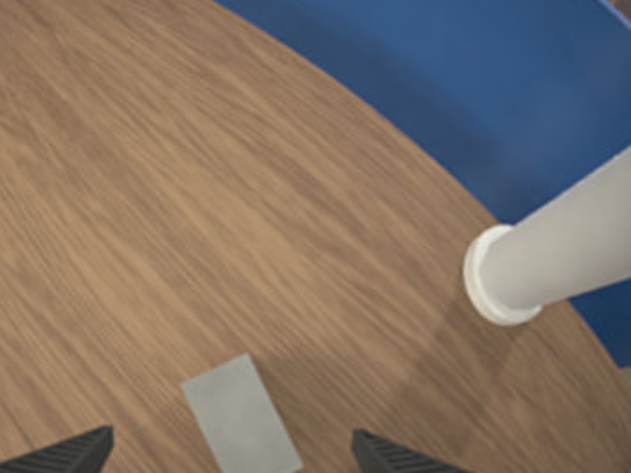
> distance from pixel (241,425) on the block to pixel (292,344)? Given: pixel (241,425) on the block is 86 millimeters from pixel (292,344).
86 millimeters
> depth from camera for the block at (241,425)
About 216 millimeters
